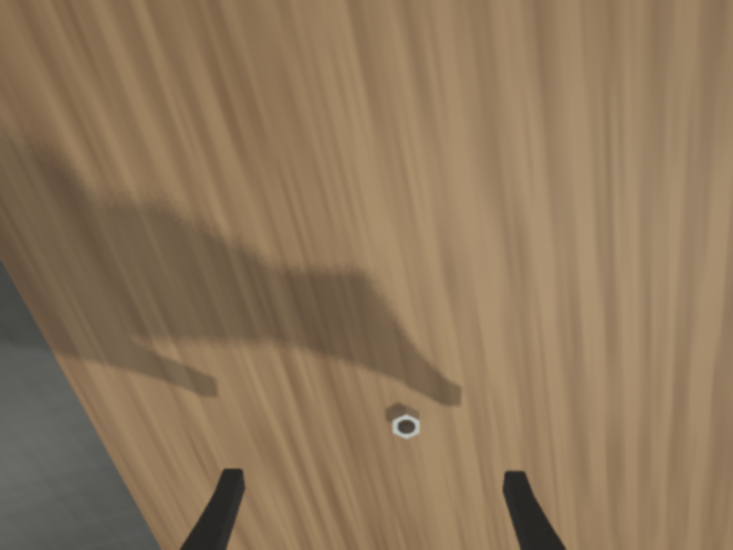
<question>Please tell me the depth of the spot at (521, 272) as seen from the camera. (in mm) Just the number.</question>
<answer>153</answer>
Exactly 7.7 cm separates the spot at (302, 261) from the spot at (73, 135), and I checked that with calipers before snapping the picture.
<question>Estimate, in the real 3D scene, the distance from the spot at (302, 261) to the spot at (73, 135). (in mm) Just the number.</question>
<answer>77</answer>
